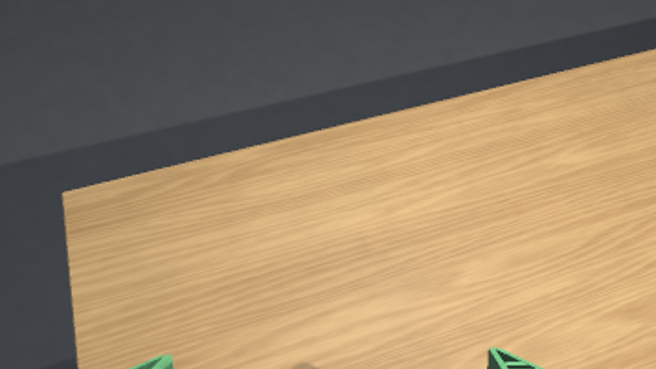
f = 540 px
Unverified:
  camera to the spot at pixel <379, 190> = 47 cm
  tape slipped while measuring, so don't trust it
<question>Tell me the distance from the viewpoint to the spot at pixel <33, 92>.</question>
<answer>154.5 cm</answer>
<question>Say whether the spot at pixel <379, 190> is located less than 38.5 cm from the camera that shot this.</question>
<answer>no</answer>
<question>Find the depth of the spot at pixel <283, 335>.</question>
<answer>48.9 cm</answer>
